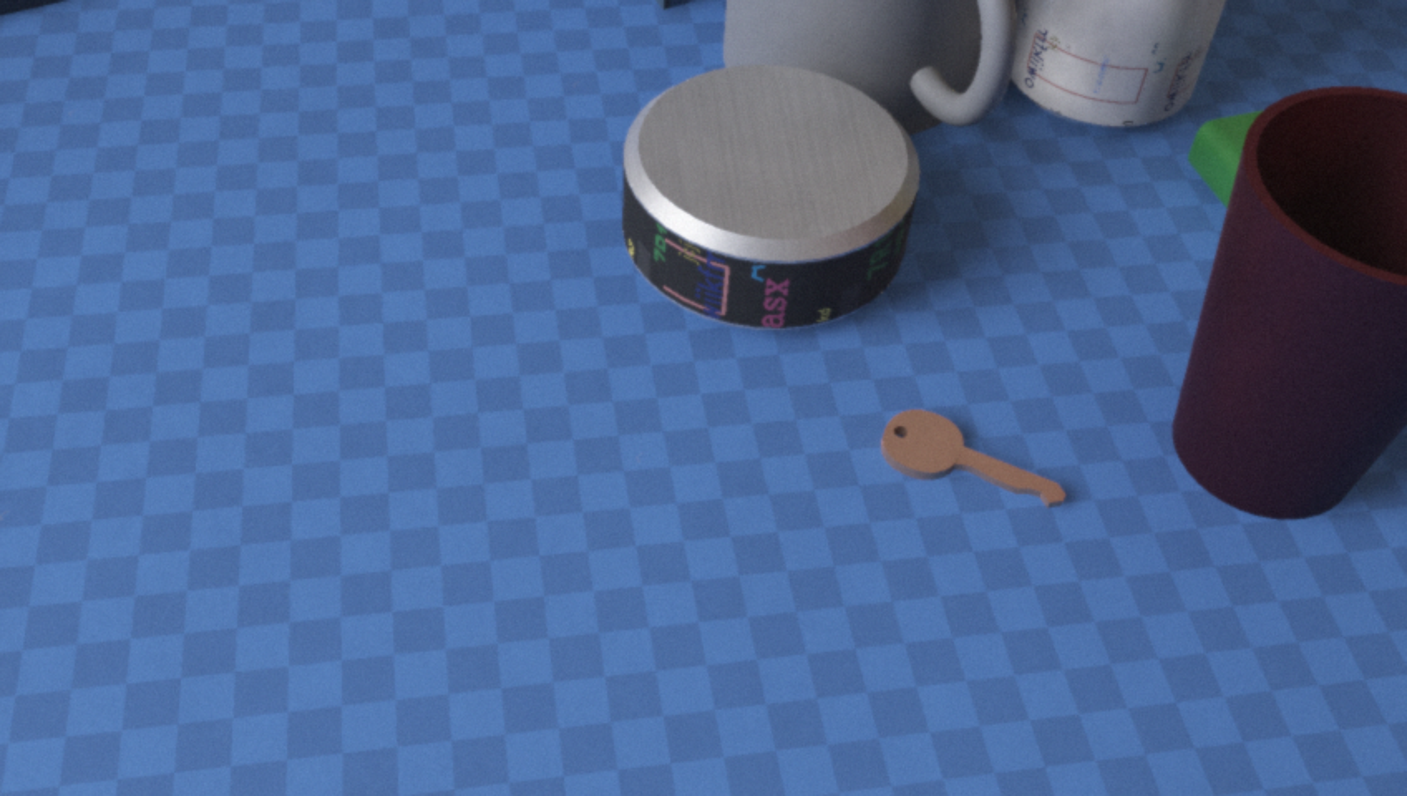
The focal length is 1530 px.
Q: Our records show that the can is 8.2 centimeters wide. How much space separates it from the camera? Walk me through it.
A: Actual size = 8.2 cm (your figure)
Edges: (623, 197), (915, 197)
Size in pixels = 915 − 623 = 292 px
Distance from the camera = focal length × actual size / size in pixels = 1530 × 8.2 / 292 = 43.0 cm
